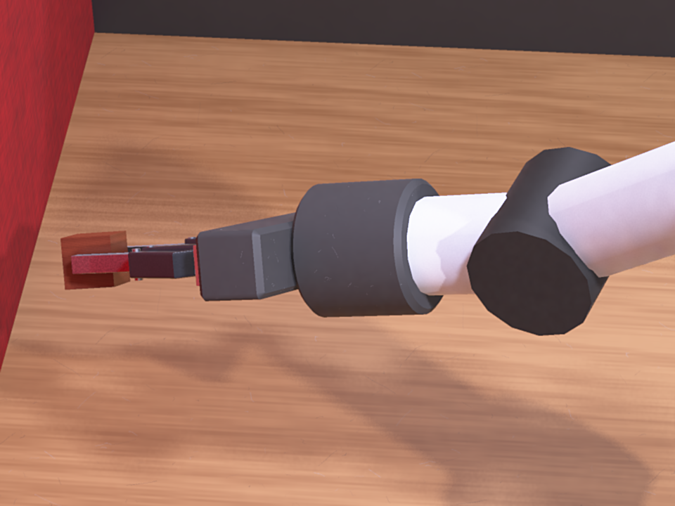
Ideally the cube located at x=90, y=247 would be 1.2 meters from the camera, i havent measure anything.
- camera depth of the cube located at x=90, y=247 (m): 1.31
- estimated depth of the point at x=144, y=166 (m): 1.63
